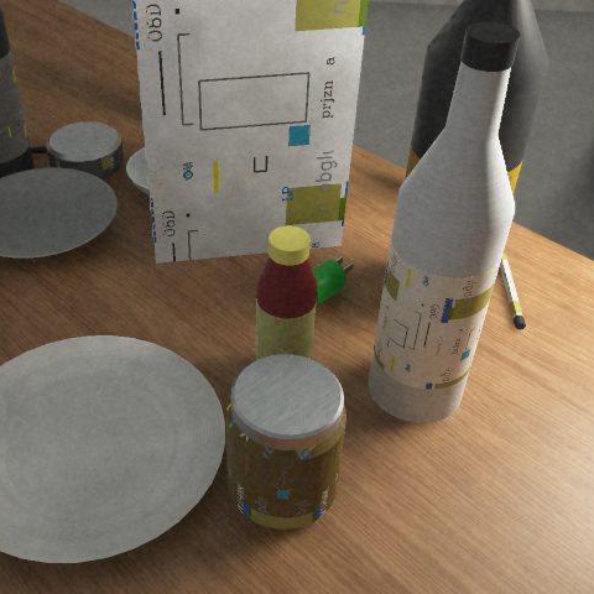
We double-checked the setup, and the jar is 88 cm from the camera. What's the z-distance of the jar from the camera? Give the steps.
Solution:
Depth ~ 88.0 cm (given)
Answer: 88.0 cm
